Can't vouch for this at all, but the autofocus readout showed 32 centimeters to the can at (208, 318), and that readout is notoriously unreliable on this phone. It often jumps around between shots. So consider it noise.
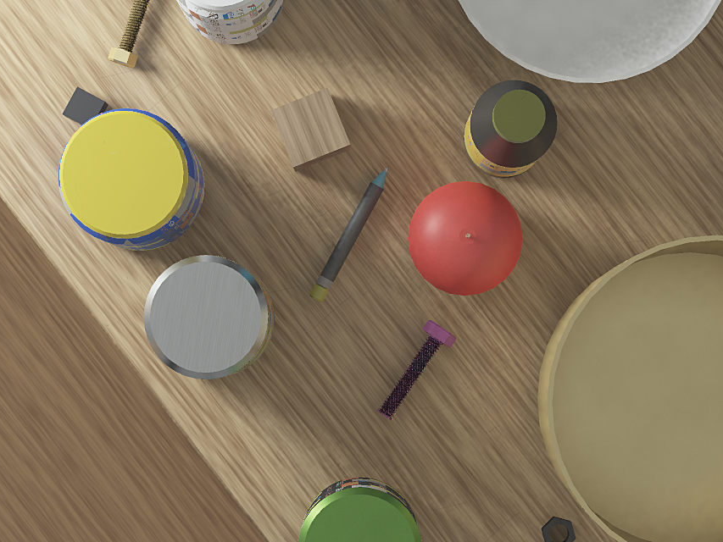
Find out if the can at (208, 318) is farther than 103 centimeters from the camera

Yes

